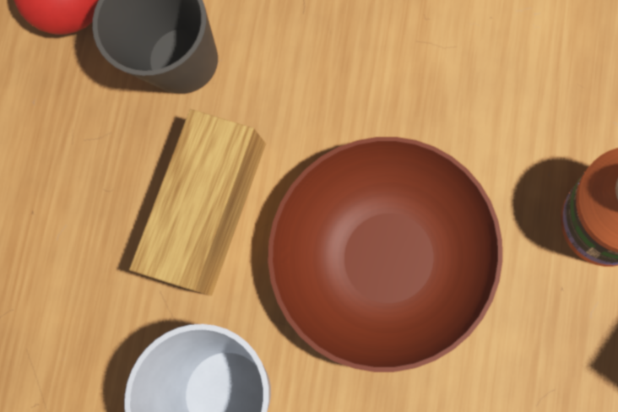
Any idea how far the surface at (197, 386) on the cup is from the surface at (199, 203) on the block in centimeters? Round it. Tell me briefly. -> About 13 cm, straight-line.
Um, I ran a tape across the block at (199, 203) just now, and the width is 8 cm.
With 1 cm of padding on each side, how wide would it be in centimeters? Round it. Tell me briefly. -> Going by the figure you gave, it's 10 cm.
